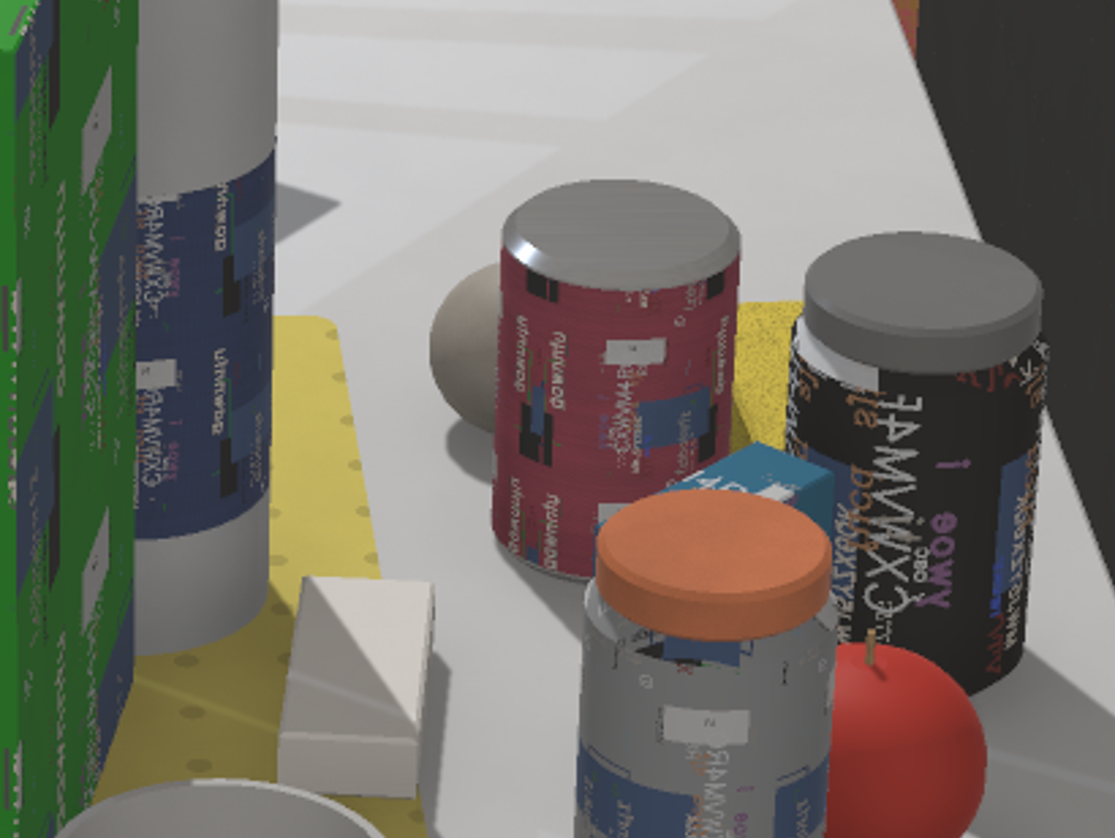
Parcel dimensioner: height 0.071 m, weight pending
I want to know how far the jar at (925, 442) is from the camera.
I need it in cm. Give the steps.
Actual size ≈ 7.5 cm
Edge pixels: (784, 450), (1036, 470)
Size in the image = √((1036 - 784)² + (470 - 450)²) = 253 px
Focal length ≈ 6300 px
Depth = focal length · actual size / size in the image = 6300 · 7.5 / 253 = 186.8 cm
